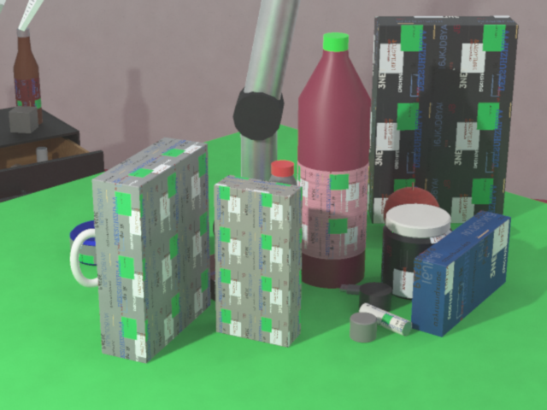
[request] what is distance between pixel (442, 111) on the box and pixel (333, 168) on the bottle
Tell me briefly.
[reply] That's roughly 0.27 meters.
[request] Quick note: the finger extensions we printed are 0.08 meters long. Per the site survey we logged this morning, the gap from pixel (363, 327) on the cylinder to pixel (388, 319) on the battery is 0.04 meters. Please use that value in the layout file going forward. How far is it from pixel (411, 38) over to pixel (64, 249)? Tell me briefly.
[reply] I get 0.51 meters.
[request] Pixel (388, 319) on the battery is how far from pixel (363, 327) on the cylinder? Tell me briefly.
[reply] It comes to 0.04 meters.
